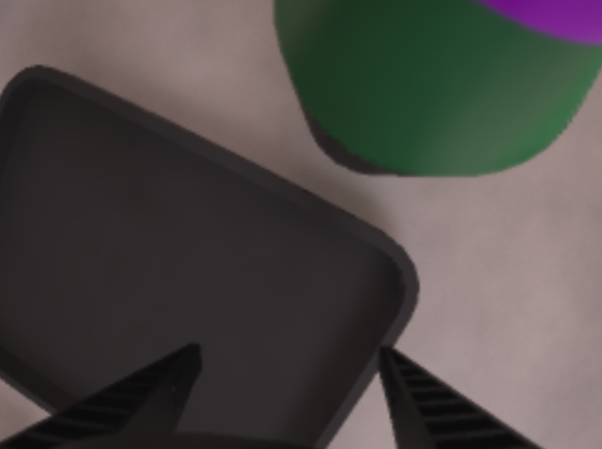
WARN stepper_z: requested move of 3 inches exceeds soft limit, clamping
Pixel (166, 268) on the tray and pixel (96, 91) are 3 inches apart.
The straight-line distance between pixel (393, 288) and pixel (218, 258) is 3 inches.
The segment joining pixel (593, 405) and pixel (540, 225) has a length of 4 inches.
